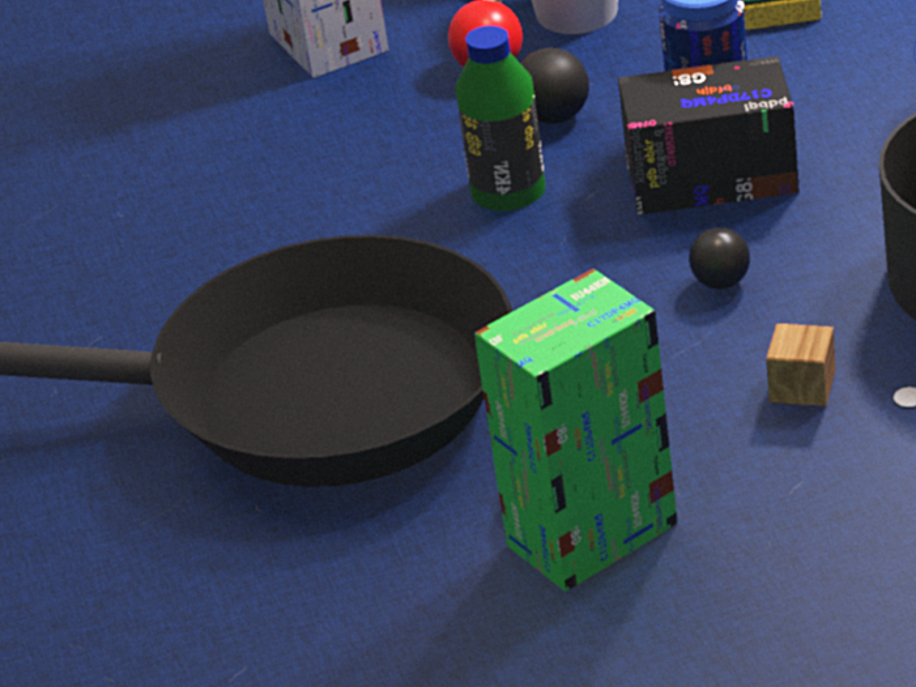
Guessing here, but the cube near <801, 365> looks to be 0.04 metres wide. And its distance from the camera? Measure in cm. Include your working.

Actual size: about 4.6 cm
Endpoints: (766, 362), (835, 367)
Apparent size = sqrt((835 - 766)^2 + (367 - 362)^2) = 69 px
Focal length: about 2990 px
Distance from the camera = focal length * actual size / apparent size = 2990 * 4.6 / 69 = 199.3 cm
